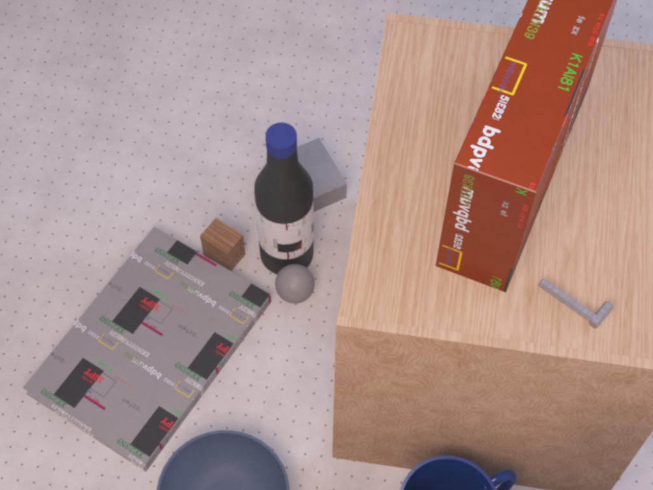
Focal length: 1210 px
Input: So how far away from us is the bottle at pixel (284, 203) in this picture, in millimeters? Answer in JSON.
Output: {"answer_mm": 1198}
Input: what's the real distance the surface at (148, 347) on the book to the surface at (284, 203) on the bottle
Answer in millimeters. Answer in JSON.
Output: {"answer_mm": 219}
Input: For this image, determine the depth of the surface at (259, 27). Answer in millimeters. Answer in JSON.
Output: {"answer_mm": 1494}
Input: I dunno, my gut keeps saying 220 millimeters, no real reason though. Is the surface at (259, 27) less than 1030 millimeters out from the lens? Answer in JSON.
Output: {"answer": false}
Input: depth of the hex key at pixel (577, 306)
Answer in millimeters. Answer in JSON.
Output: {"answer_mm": 950}
